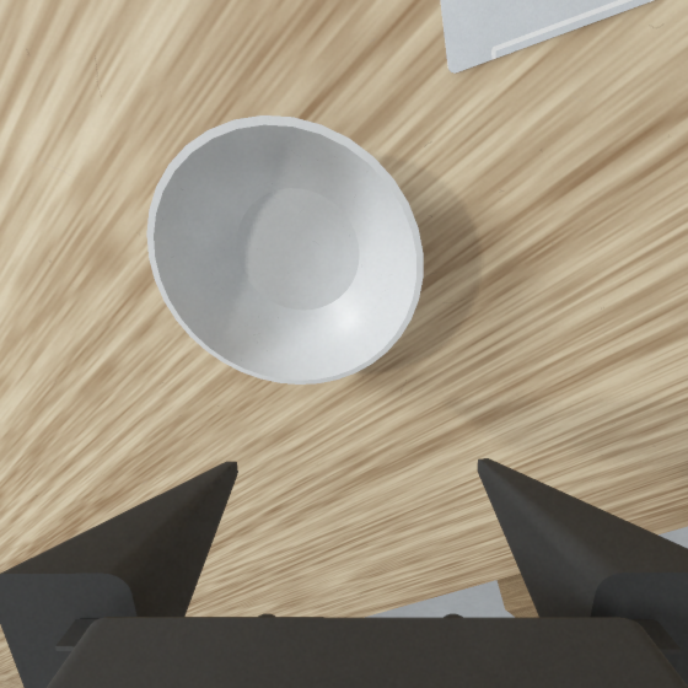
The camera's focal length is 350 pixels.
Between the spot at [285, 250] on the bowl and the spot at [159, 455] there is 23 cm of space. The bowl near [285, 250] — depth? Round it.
19 cm

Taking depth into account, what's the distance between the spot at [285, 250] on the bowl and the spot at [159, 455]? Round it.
23 cm

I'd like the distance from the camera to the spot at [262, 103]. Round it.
16 cm

